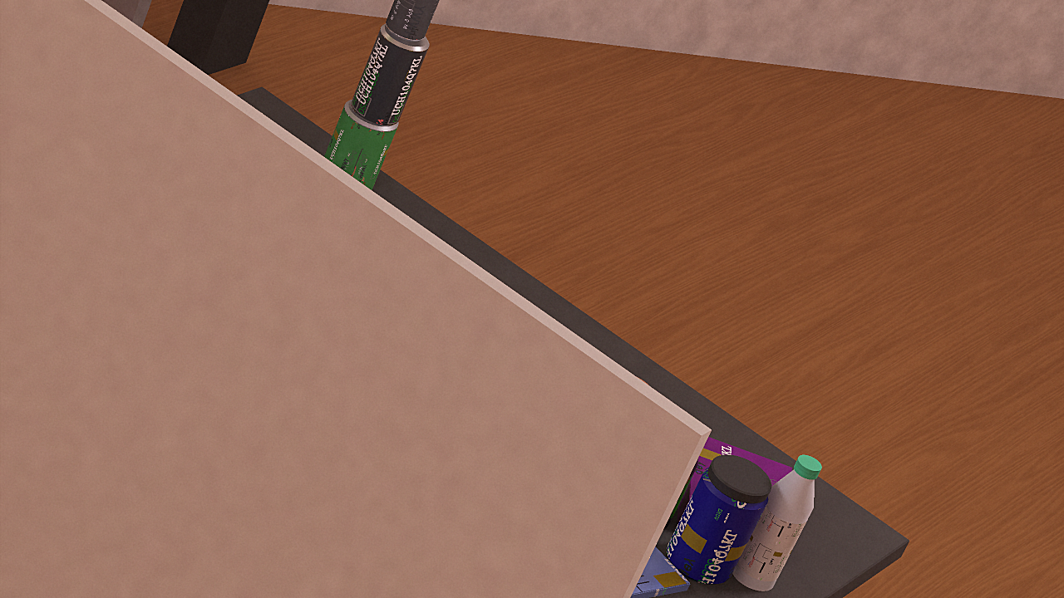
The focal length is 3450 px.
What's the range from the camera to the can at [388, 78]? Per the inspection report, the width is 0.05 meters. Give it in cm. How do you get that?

Physical span ≈ 5.0 cm, as given
Edge pixels: (365, 66), (413, 85)
Apparent span = sqrt((413 - 365)^2 + (85 - 66)^2) = 52 px
Distance from the camera = focal length * physical span / apparent span = 3450 * 5.0 / 52 = 331.7 cm
